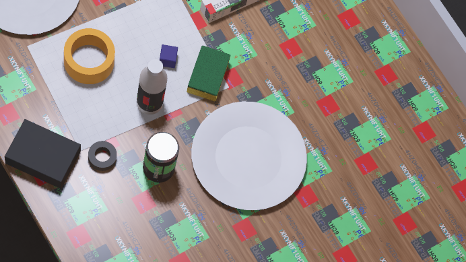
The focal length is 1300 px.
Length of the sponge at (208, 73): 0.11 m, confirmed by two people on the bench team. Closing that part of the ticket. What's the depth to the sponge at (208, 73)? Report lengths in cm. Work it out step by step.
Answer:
Physical size ~ 11.0 cm, as given
Edges: (200, 96), (216, 50)
Size in the image = sqrt((216 - 200)**2 + (96 - 50)**2) = 49 px
Depth = focal length * physical size / size in the image = 1300 * 11.0 / 49 = 291.8 cm
